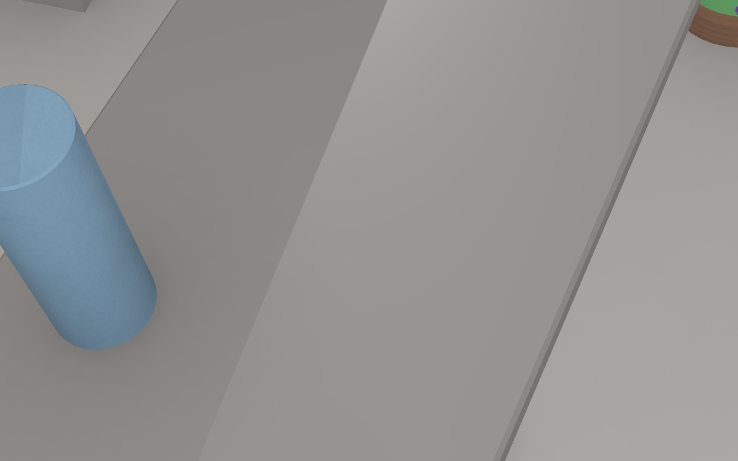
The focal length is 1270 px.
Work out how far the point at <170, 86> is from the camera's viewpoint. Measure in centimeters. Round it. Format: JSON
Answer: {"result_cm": 28}
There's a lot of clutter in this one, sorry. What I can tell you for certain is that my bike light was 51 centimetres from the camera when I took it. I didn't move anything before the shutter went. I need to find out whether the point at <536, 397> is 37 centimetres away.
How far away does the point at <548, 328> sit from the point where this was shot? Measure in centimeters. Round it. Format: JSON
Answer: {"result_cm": 24}
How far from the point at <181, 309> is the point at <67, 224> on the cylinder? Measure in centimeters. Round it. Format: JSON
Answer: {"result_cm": 4}
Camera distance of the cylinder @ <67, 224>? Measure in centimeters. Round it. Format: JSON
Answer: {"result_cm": 22}
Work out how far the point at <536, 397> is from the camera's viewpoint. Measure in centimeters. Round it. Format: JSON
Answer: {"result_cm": 35}
